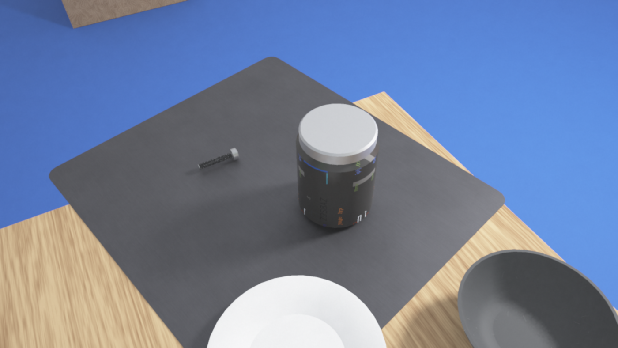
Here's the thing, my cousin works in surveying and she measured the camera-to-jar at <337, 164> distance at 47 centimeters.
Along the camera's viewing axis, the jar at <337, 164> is 47 centimeters out.
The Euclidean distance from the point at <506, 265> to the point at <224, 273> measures 29 centimeters.
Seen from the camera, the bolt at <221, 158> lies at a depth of 61 centimeters.
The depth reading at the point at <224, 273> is 51 centimeters.
